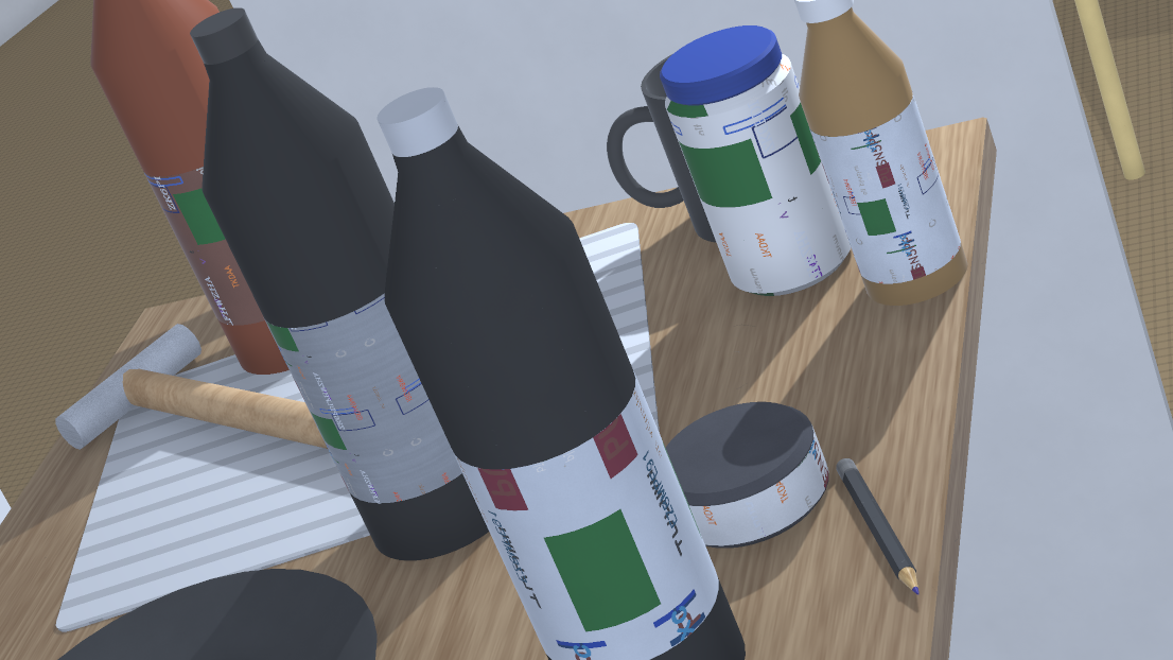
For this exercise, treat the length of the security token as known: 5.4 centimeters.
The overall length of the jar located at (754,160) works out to 15.9 centimeters.
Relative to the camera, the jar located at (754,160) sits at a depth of 128.2 centimeters.
